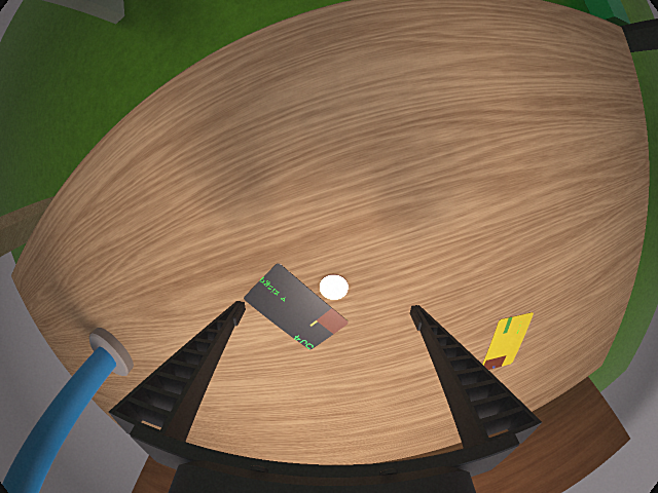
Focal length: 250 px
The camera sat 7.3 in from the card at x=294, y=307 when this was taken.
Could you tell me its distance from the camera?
7.3 in

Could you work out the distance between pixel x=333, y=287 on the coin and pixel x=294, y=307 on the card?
approx. 1.4 in

